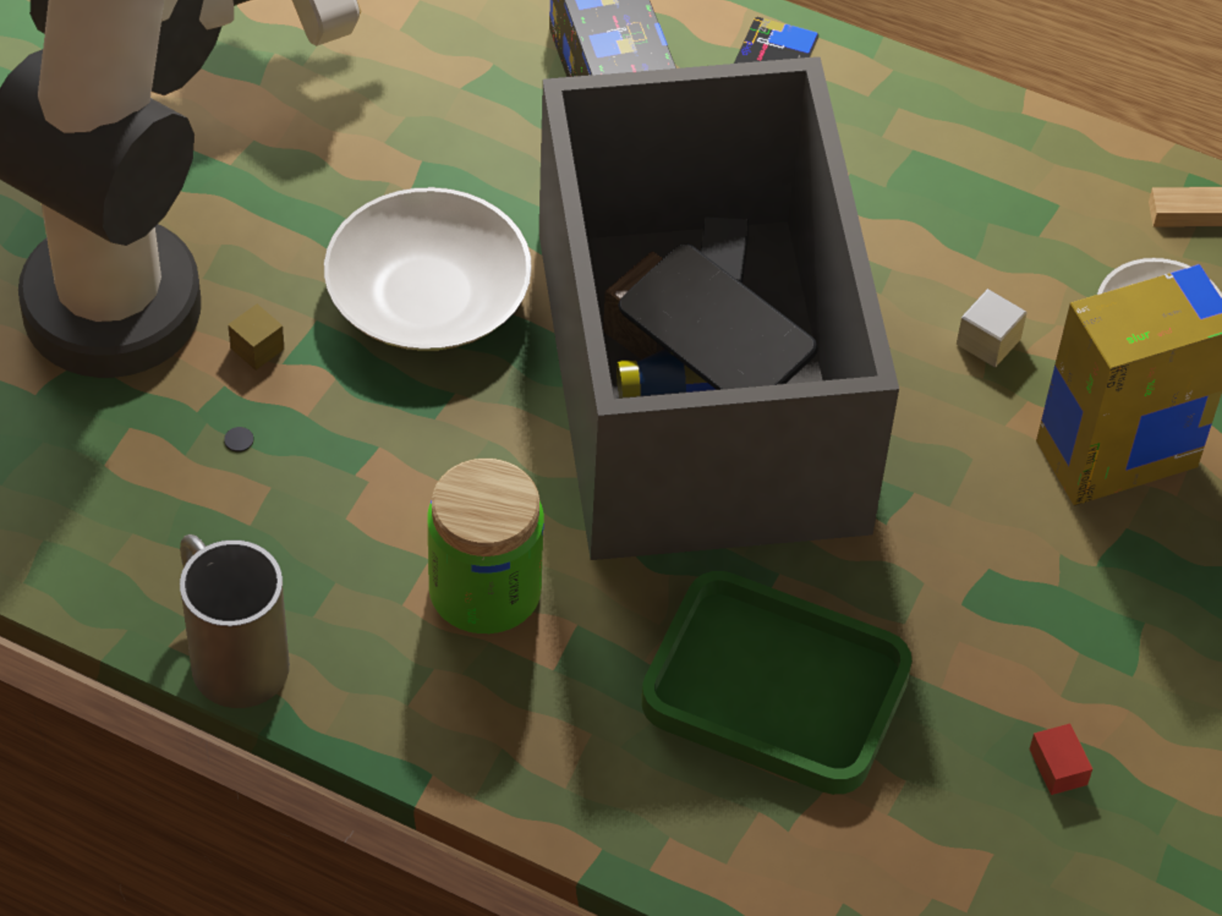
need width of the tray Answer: 0.5 ft
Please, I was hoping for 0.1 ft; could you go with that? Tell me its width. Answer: 0.5 ft
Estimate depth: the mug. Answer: 6.7 ft
